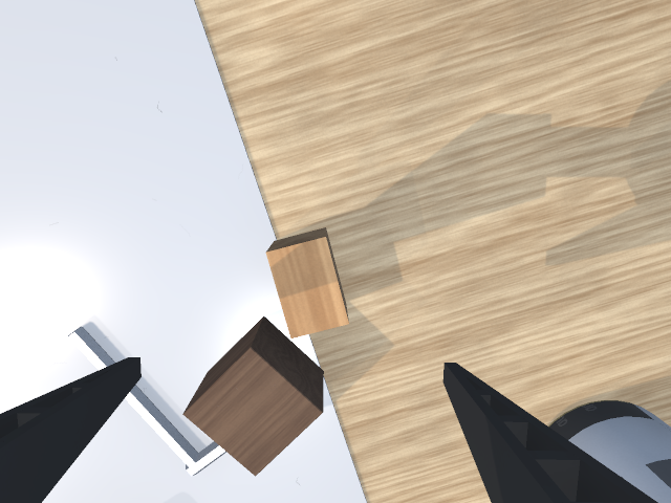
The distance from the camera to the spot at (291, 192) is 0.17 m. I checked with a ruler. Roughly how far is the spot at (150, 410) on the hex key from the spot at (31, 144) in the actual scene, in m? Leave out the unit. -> 0.106
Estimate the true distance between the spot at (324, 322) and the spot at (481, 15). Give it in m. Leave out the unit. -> 0.119
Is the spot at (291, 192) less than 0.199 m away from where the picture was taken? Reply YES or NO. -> YES
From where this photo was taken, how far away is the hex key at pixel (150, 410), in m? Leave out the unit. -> 0.177
